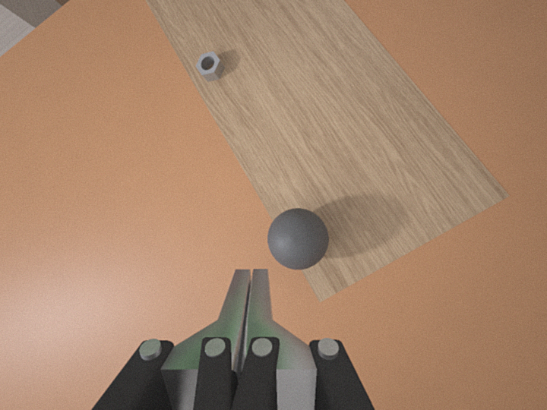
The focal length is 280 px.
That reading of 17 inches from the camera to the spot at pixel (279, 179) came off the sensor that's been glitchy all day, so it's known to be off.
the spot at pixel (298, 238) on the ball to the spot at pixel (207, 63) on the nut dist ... 11.5 inches
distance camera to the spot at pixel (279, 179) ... 14.1 inches
